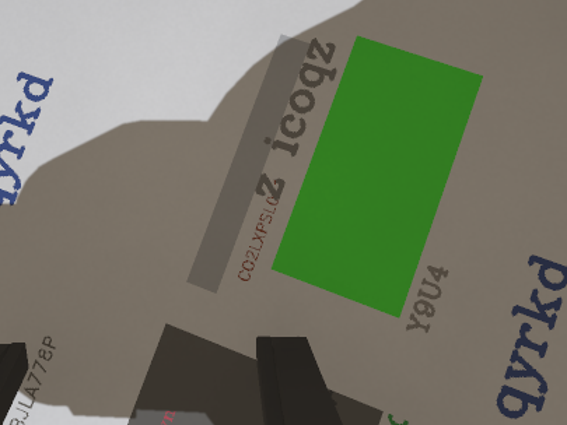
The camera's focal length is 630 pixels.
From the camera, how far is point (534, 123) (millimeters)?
111 mm
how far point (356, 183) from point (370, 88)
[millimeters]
17 mm
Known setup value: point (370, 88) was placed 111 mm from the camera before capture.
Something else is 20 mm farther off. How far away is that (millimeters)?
131 mm
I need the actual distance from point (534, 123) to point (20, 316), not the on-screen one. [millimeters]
94 mm
